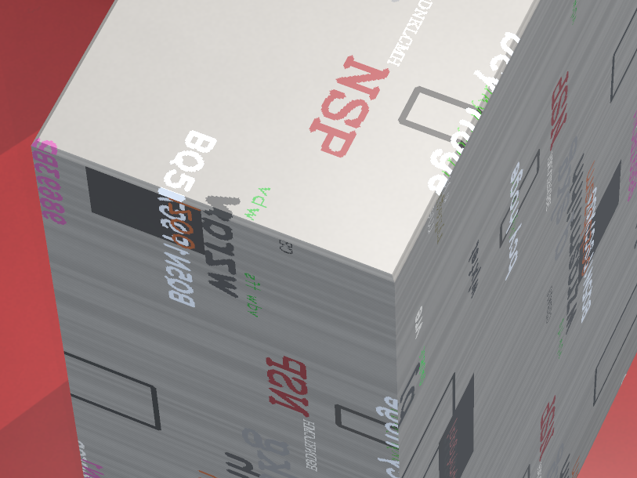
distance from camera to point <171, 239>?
I'd estimate 68.3 centimetres.
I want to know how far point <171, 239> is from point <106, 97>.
Straight line: 2.5 centimetres.
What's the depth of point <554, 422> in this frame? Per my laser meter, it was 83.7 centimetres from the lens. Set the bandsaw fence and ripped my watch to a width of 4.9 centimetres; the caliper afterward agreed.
It's 83.7 centimetres away.
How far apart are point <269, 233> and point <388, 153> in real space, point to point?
I get 2.4 centimetres.
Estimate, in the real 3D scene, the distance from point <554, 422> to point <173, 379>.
It comes to 13.4 centimetres.
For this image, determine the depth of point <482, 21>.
The camera is 68.6 centimetres from point <482, 21>.
